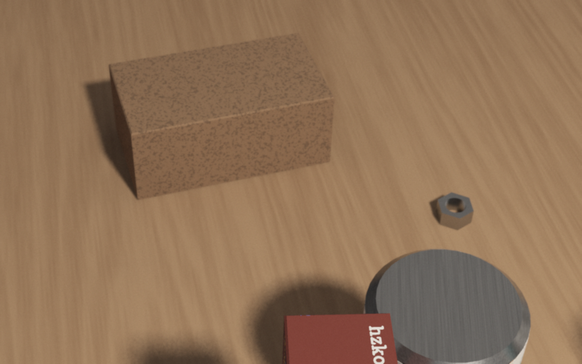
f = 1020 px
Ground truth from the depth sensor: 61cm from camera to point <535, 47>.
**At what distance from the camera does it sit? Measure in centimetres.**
It's 61cm.

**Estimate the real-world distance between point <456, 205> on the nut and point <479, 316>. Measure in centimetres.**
17.9cm

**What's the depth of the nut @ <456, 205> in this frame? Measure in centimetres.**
The camera is 50.6cm from the nut @ <456, 205>.

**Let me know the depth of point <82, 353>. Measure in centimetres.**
Depth: 43.9cm.

